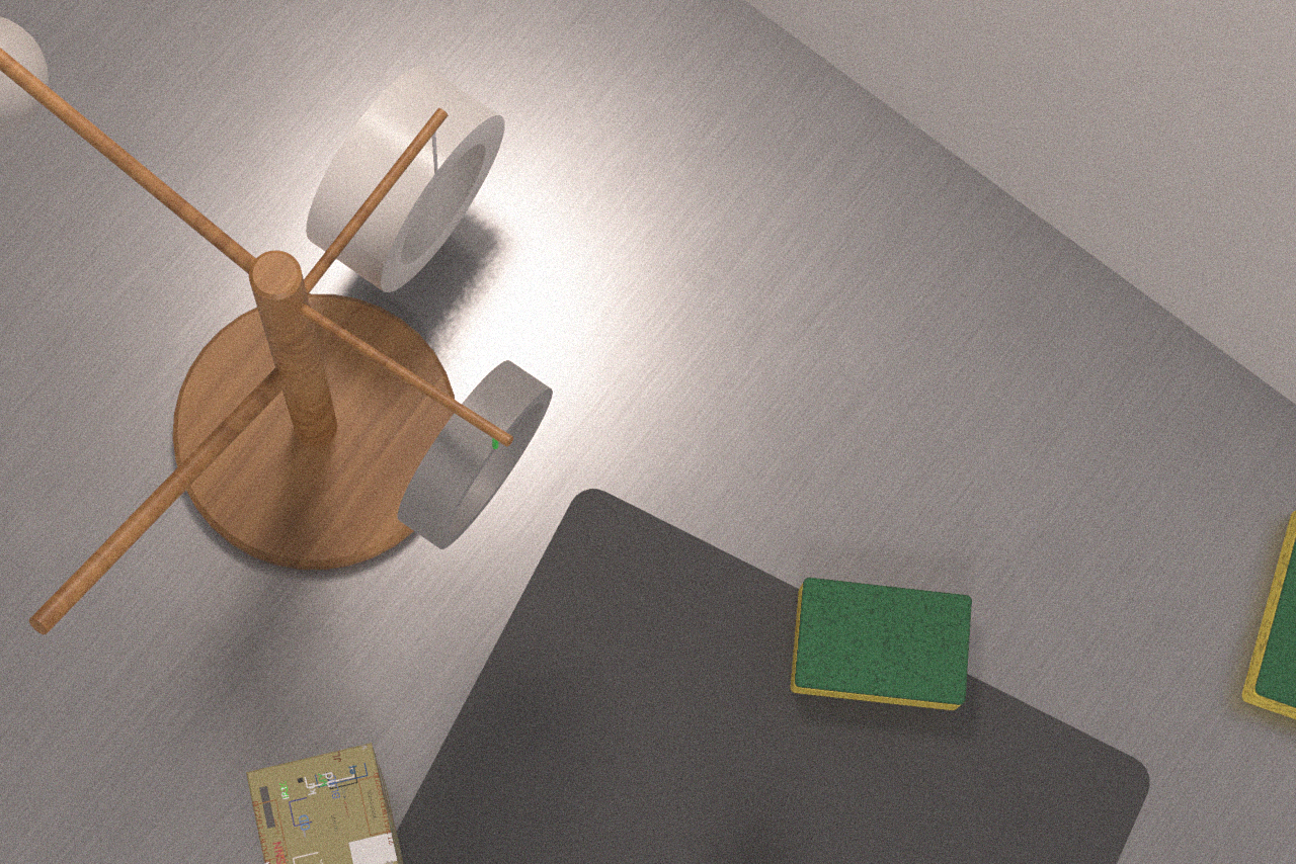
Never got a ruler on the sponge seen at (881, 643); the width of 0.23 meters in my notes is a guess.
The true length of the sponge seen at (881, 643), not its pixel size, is 0.09 meters.
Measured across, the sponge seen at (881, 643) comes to 0.06 meters.
